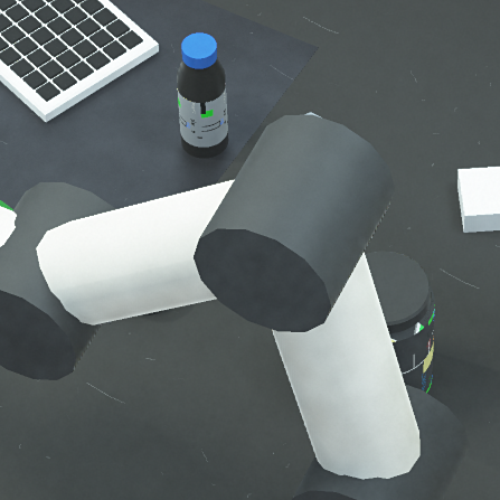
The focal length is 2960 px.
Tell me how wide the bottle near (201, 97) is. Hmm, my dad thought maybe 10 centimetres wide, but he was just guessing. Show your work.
Distance ≈ 255.5 cm
Edge pixels: (178, 97), (225, 94)
Size in the image = √((225 - 178)² + (97 - 94)²) = 47 px
Actual size = distance × size in the image / focal length = 255.5 × 47 / 2960 = 4.1 cm
